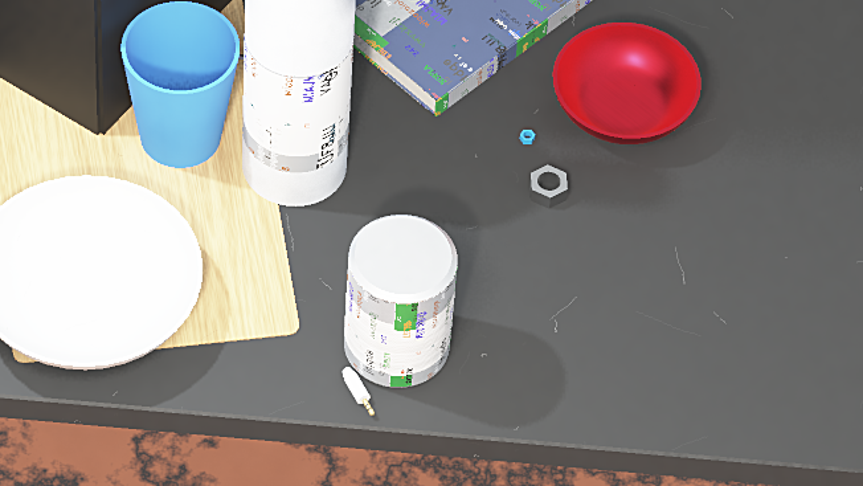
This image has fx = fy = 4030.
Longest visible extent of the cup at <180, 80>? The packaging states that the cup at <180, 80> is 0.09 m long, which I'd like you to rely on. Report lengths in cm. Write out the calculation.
Real size ~ 9.0 cm, as given
No estimate is needed, so the answer is 9.0 cm.
